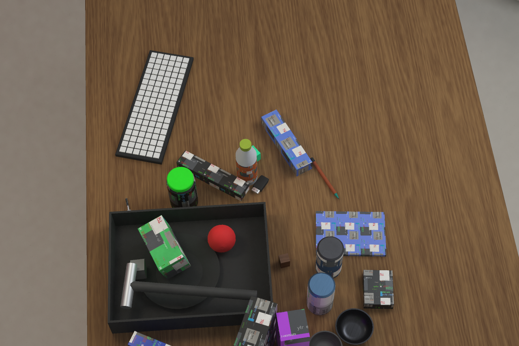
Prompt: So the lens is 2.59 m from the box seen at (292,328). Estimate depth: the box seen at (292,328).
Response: 2.59 m

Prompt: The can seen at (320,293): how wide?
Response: ~0.08 m

